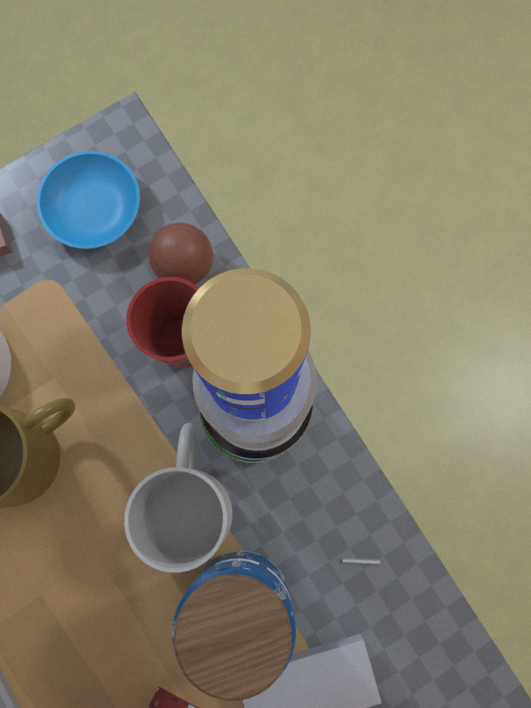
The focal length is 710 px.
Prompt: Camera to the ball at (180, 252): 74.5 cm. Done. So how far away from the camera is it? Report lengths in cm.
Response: 74.5 cm.

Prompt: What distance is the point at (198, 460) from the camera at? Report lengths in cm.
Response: 77.5 cm.

